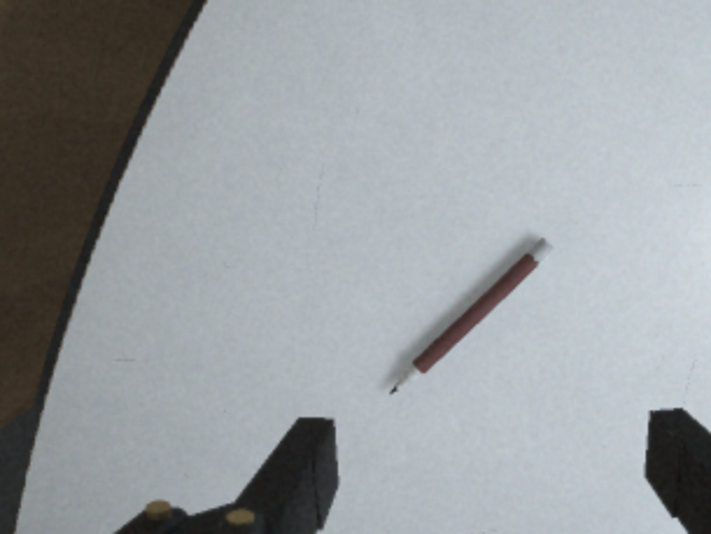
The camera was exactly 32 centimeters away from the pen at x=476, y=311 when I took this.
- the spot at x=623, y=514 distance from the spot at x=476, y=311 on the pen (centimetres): 17.1
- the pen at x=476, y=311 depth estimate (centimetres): 32
